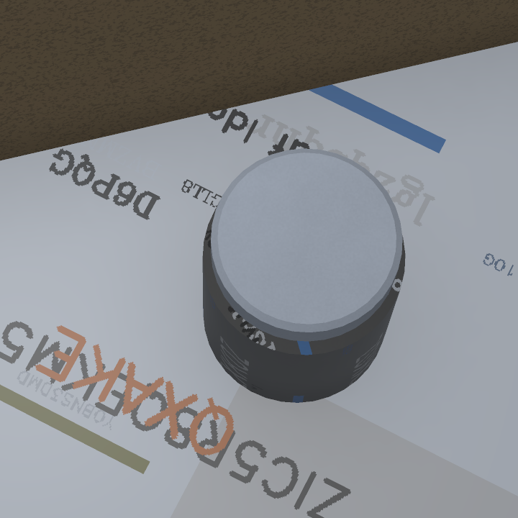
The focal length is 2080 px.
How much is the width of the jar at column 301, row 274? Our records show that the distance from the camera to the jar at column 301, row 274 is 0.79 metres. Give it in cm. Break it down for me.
Depth: about 79.0 cm, as given
Edges: (203, 275), (403, 275)
Size in pixels = 403 - 203 = 200 px
Actual size = depth * size in pixels / focal length = 79.0 * 200 / 2080 = 7.6 cm
